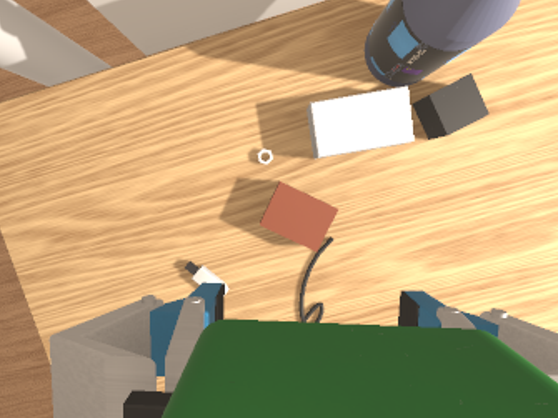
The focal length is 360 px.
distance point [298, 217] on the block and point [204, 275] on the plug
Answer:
0.108 metres
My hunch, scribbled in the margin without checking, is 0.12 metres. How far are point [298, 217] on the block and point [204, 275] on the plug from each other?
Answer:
0.108 metres
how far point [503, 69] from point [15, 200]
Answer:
0.473 metres
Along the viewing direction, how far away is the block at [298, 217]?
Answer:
0.317 metres
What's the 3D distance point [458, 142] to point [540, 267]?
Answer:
0.145 metres
